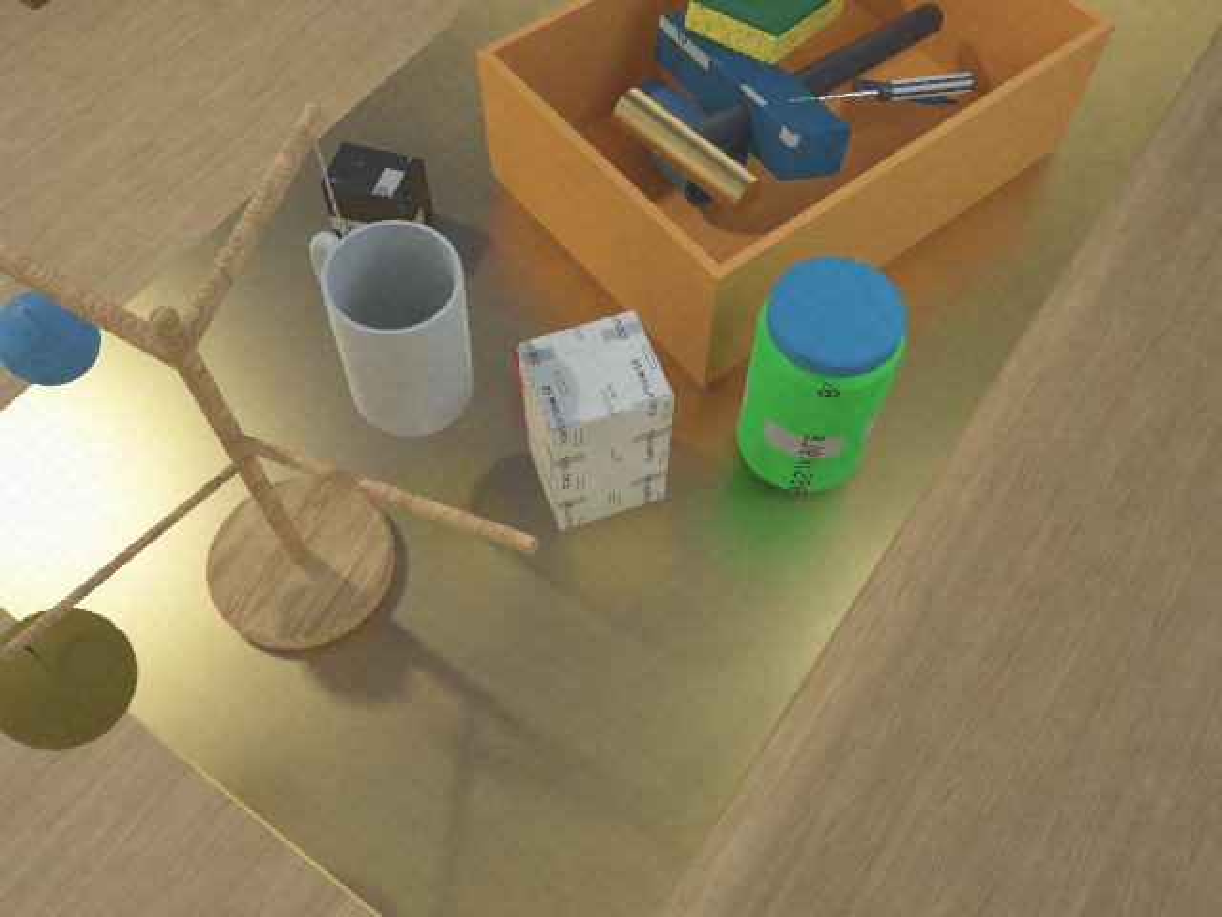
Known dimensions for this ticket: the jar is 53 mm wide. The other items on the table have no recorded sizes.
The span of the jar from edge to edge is 53 mm.
